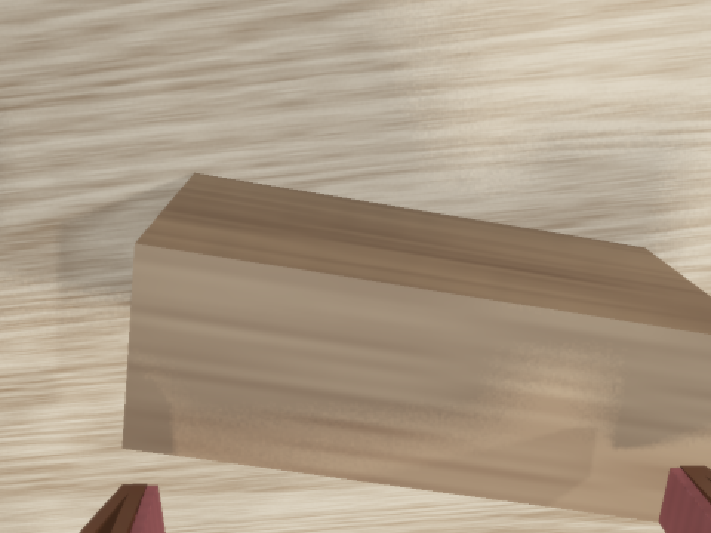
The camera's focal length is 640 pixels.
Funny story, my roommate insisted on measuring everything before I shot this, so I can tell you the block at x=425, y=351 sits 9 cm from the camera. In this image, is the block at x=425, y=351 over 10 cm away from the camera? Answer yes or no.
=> no
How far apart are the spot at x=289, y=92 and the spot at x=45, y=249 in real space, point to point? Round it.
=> 6 cm
